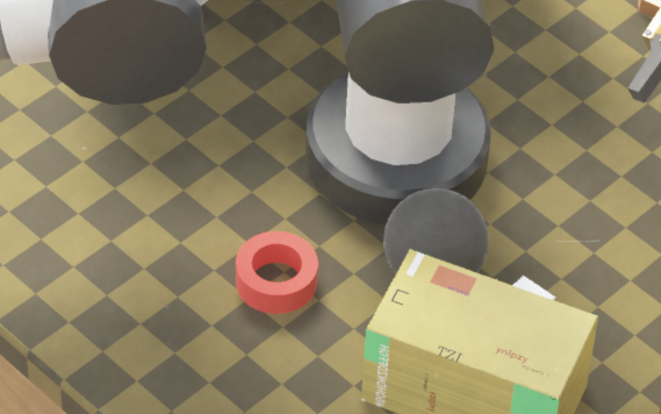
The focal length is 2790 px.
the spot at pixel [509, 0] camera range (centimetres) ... 196
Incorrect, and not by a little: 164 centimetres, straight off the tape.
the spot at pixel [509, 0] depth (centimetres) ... 164
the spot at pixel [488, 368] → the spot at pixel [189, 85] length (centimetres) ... 30
